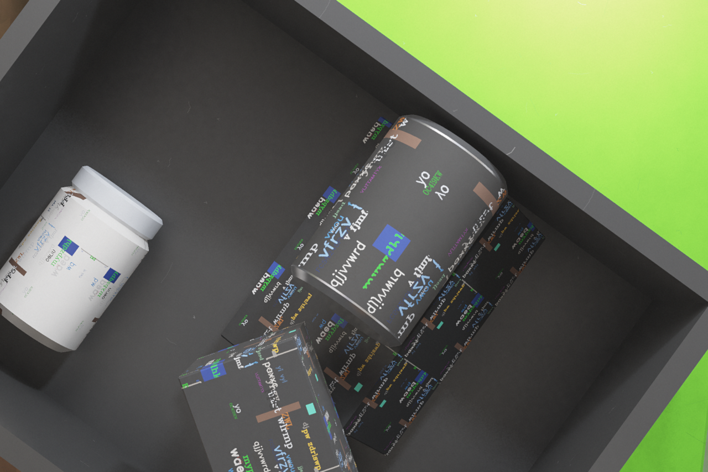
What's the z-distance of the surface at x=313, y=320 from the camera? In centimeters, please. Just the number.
95.6
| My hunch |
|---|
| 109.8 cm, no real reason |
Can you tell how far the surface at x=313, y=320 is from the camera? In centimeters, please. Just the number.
95.6
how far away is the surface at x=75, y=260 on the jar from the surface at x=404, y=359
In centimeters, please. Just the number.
20.4
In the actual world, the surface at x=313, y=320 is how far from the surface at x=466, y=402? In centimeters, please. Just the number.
13.6
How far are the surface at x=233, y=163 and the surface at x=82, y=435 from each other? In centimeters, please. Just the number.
19.4
